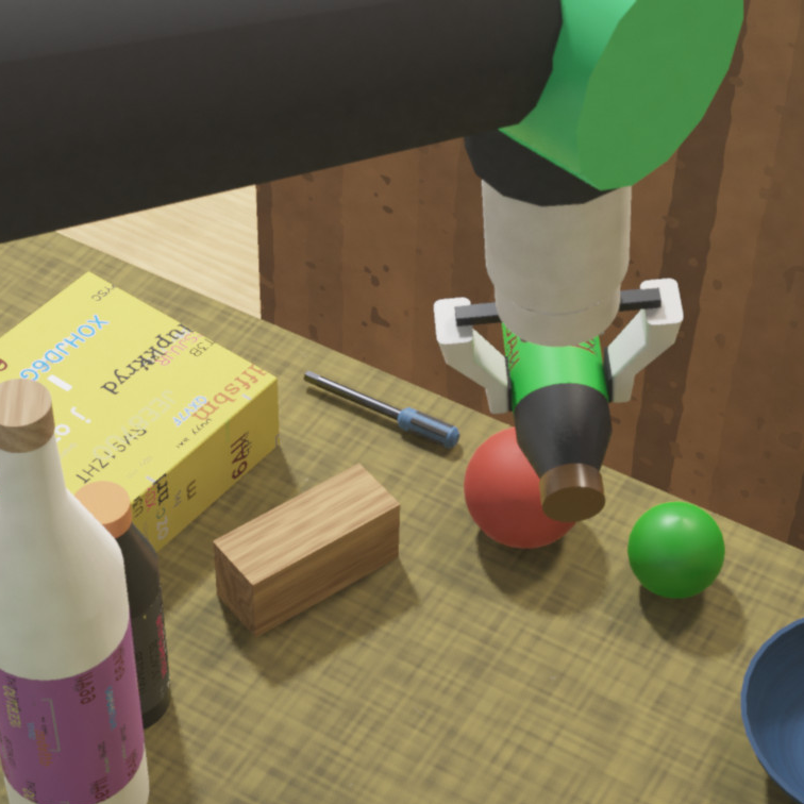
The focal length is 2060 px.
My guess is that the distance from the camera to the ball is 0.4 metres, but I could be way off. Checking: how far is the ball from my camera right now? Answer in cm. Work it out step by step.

Physical size ≈ 5.5 cm
Endpoints: (627, 550), (724, 550)
Size in the image = 724 - 627 = 97 px
Depth = focal length × physical size / size in the image = 2060 × 5.5 / 97 = 116.8 cm
